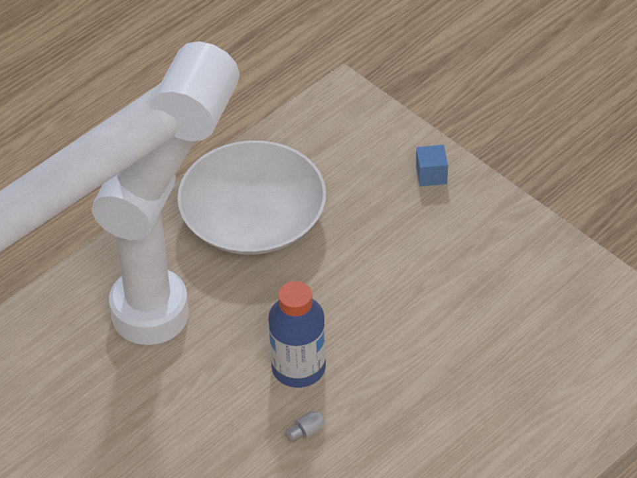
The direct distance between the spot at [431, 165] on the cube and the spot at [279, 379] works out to 0.9 ft.
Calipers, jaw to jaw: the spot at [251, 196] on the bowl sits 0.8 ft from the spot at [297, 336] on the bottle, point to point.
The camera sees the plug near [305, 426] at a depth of 5.9 ft.
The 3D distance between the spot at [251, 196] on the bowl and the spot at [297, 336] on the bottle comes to 0.8 ft.
